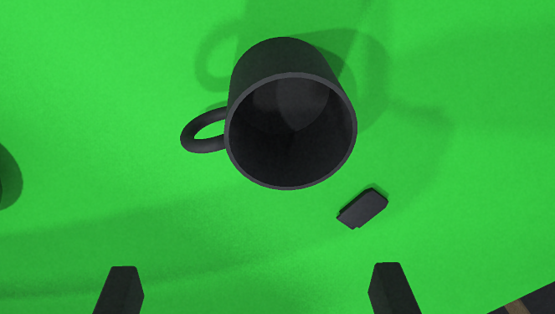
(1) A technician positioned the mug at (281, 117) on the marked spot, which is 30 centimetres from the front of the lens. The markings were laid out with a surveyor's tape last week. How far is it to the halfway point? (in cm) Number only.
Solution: 15
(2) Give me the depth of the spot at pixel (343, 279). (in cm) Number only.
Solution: 41.9
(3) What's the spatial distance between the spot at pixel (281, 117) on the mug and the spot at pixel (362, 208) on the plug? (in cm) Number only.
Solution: 12.7
